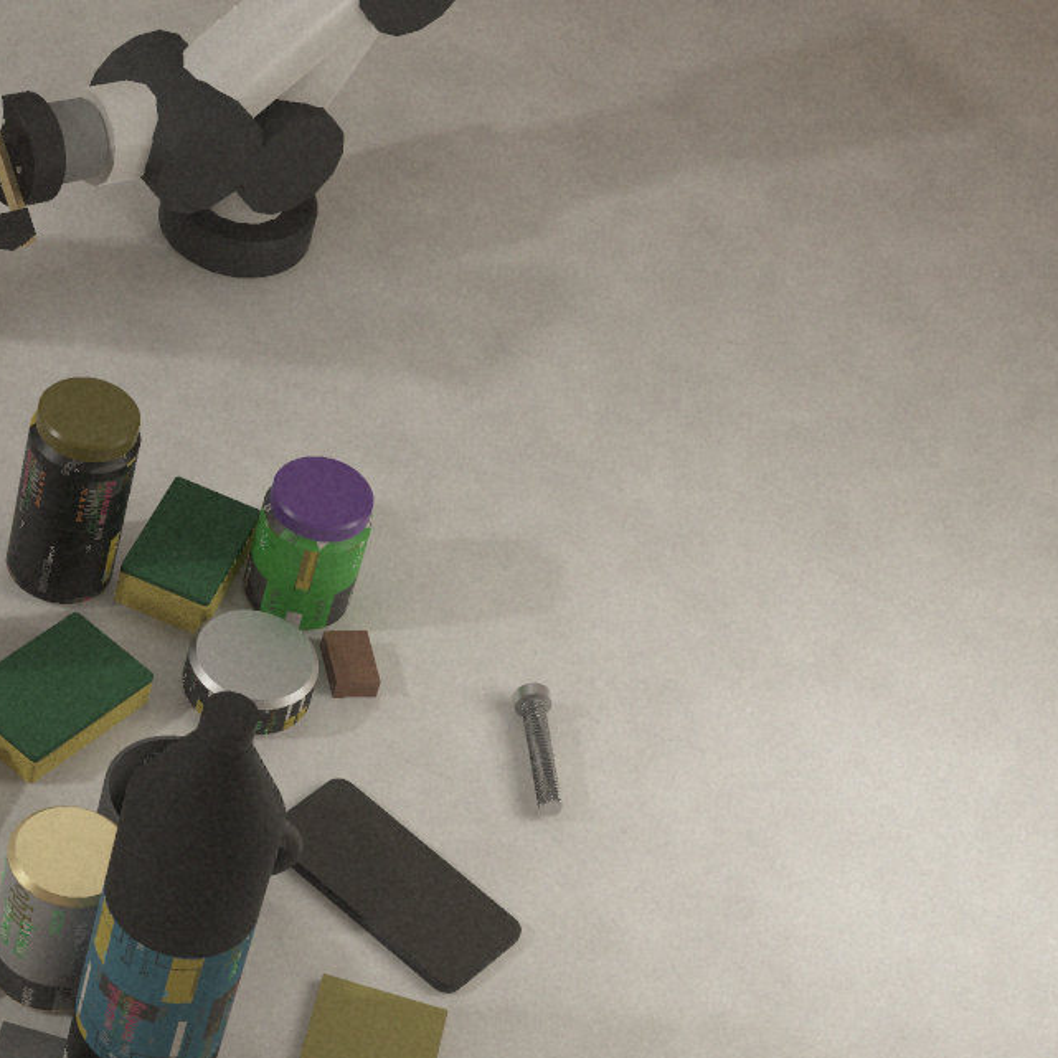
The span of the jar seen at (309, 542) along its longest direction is 0.4 ft.
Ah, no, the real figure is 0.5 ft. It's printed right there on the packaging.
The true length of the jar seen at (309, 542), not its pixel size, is 0.5 ft.
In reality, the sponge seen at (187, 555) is 0.3 ft wide.
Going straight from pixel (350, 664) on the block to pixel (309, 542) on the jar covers 0.4 ft.
